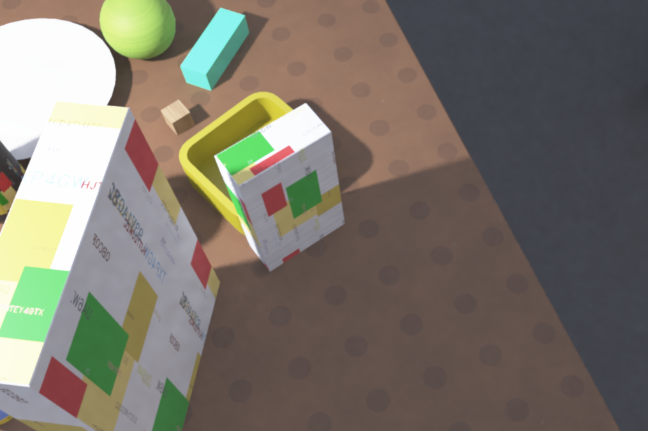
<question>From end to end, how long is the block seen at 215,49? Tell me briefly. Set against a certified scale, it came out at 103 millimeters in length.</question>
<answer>103 millimeters end to end.</answer>
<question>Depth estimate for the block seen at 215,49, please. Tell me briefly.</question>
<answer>883 millimeters from the camera.</answer>
